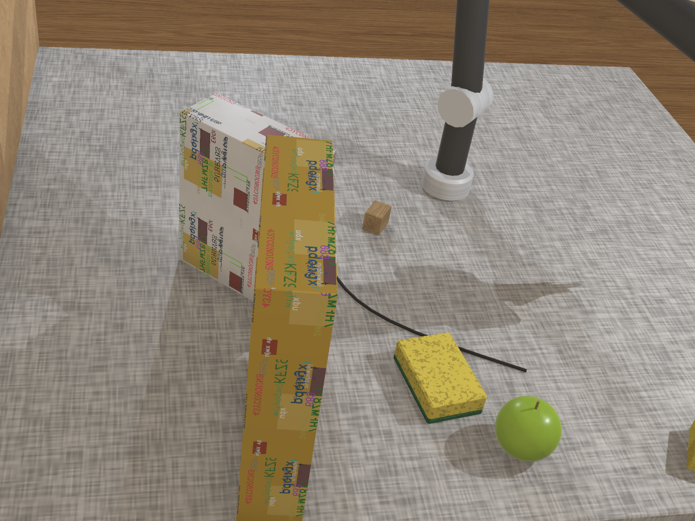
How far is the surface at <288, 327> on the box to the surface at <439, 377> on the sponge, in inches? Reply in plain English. Close to 12.7 inches.
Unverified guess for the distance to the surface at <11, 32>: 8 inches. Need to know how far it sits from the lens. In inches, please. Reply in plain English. Close to 45.1 inches.
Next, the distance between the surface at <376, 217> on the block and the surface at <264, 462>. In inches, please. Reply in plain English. approx 18.2 inches
